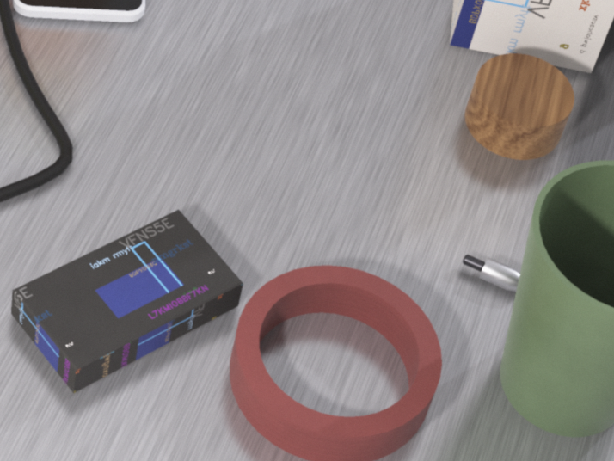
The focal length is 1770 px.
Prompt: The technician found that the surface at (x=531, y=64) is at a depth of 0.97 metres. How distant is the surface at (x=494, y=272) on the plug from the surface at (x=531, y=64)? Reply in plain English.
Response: It comes to 0.138 metres.

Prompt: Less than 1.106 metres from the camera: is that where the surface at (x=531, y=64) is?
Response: yes

